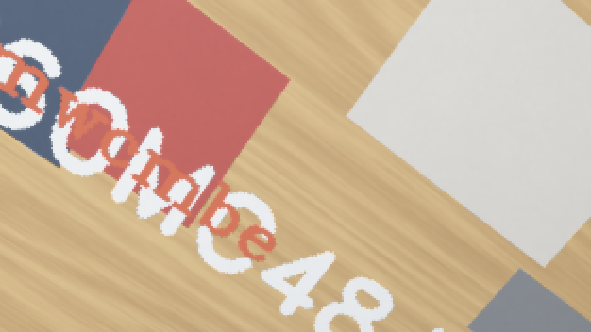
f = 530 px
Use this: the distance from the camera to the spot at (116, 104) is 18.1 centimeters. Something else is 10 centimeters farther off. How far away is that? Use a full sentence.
It works out to 28.1 centimeters.

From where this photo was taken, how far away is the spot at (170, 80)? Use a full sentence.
In camera coordinates, the spot at (170, 80) has a depth of 17.7 centimeters.

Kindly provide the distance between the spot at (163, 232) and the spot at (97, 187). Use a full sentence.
A string stretched from the spot at (163, 232) to the spot at (97, 187) would measure 2.5 centimeters.

